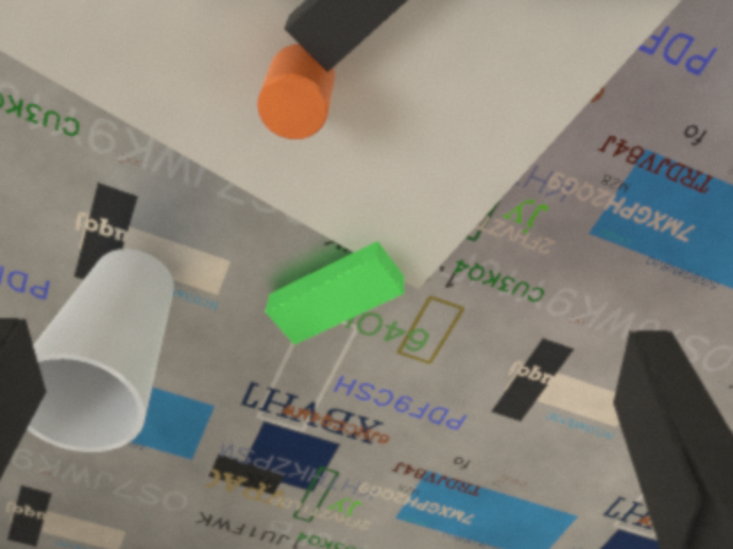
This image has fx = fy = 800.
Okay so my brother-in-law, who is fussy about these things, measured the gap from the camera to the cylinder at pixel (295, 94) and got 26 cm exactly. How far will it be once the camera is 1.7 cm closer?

24.3 cm

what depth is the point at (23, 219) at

33.2 cm

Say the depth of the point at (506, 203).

31.8 cm

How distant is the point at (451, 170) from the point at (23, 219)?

17.7 cm

